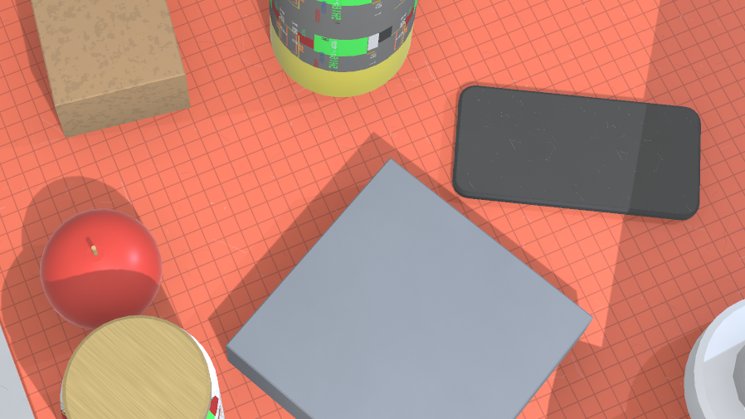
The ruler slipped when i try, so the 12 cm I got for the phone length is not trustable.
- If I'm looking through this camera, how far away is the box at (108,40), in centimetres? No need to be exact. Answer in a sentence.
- Measured from the camera, the box at (108,40) is 100 cm away.
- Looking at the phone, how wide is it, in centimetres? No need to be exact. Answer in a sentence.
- The width of the phone is 7 cm.
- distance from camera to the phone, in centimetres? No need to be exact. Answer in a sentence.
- The distance between the lens and the phone is 102 cm.
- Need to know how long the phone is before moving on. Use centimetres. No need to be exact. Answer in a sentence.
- The span of the phone along its longest direction is 15 cm.
